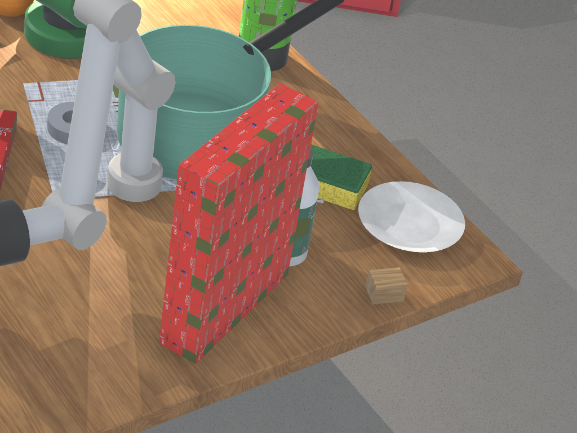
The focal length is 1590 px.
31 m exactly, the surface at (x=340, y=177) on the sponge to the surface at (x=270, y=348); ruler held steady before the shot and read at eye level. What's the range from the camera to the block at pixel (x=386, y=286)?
195 centimeters
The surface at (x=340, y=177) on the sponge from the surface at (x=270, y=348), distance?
That 31 m doesn't fit this picture. I'd estimate 31 centimeters.
